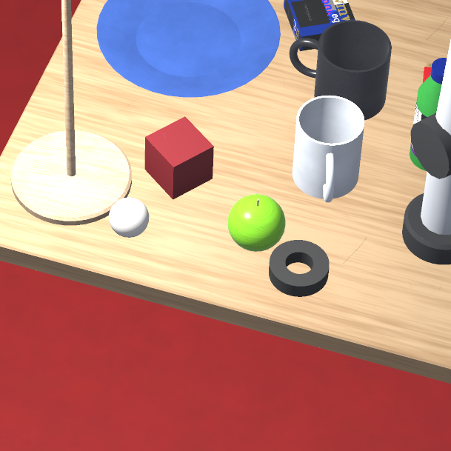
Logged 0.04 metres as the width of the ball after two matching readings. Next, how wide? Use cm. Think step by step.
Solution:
Real span = 4.0 cm (your figure)
So the width is 4.0 cm.
